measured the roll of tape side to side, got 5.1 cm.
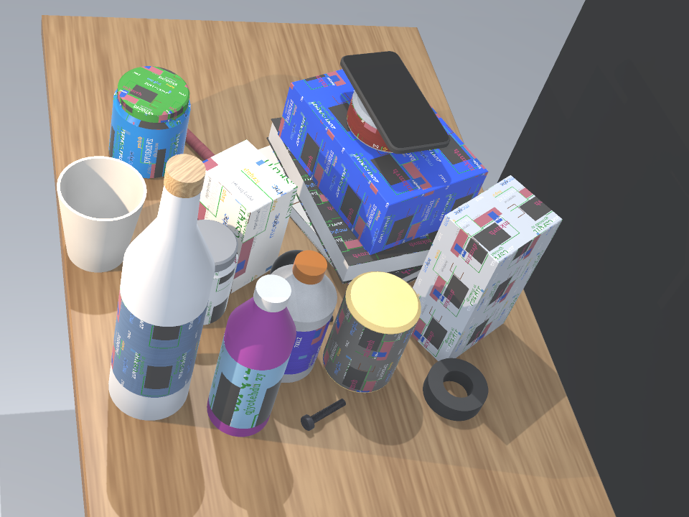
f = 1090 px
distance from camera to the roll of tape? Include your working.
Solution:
Actual size: about 5.1 cm, as given
Edges: (427, 373), (482, 405)
Size in the image = sqrt((482 - 427)^2 + (405 - 373)^2) = 64 px
Depth = focal length * actual size / size in the image = 1090 * 5.1 / 64 = 86.9 cm
